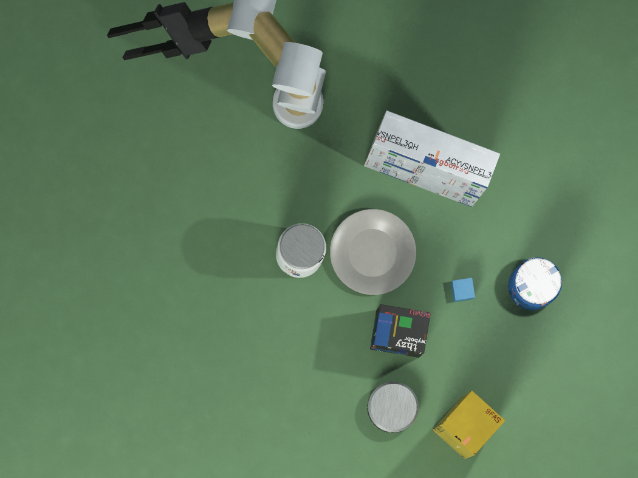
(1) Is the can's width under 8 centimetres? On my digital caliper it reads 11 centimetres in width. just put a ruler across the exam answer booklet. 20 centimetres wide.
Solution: No.
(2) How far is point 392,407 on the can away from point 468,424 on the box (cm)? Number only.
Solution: 25
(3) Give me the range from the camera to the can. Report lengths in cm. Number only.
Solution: 702
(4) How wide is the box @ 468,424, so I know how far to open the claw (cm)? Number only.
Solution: 10
